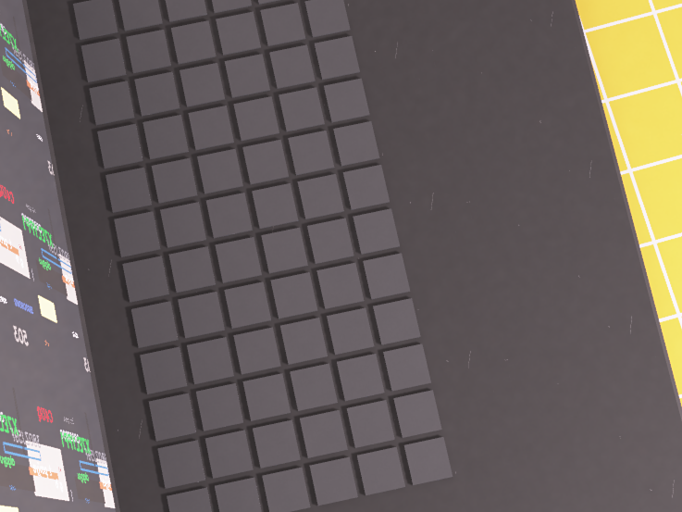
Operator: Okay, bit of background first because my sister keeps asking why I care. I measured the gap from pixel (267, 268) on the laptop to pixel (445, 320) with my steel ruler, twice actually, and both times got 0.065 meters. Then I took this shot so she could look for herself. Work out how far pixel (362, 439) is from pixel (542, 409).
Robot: 0.063 meters
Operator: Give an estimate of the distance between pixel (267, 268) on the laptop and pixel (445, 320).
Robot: 0.065 meters
